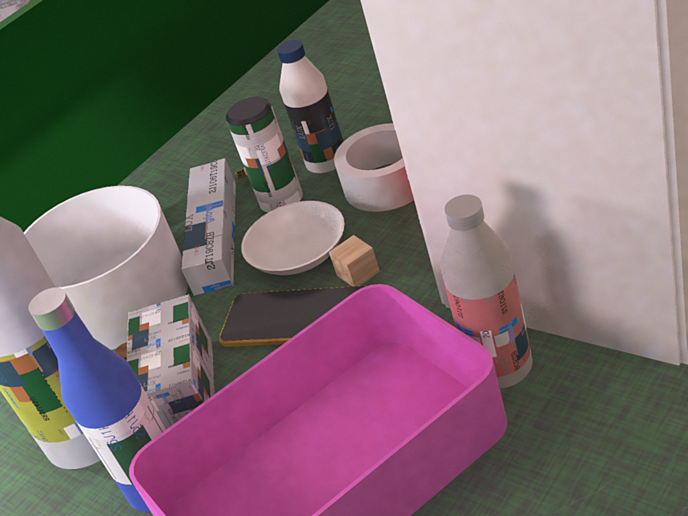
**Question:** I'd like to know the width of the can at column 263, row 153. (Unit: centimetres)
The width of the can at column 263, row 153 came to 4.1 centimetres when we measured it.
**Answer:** 4.1 centimetres

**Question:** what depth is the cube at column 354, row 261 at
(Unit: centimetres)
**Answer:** 82.3 centimetres

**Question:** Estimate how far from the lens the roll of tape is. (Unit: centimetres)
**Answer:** 88.6 centimetres

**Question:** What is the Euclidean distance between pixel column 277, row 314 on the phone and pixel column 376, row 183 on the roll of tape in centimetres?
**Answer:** 15.2 centimetres

